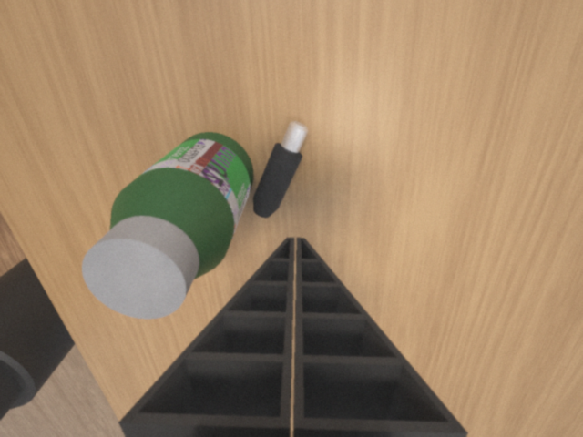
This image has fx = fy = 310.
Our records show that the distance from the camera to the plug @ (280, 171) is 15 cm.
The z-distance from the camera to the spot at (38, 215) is 18 cm.
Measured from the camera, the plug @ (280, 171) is 15 cm away.
